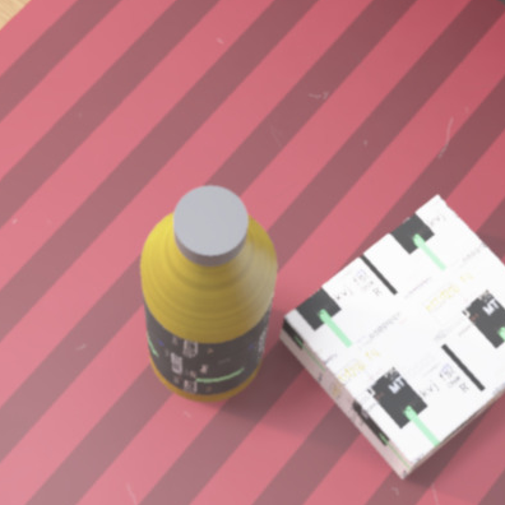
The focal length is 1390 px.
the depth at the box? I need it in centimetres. 68.9 cm
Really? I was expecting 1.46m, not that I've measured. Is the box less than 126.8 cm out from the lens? yes
